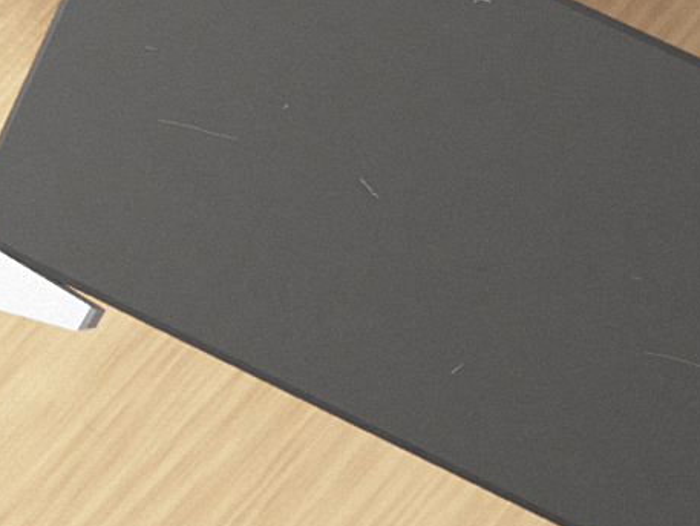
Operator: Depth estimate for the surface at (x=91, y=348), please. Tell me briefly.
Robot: Around 66.2 cm.
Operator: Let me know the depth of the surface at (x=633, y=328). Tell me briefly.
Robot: Roughly 32.9 cm.
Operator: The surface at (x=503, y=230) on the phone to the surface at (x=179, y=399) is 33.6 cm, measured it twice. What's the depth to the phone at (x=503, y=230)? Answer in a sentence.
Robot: The camera is 33.2 cm from the phone at (x=503, y=230).
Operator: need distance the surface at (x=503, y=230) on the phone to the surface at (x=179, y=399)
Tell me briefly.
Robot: Straight line: 33.6 cm.
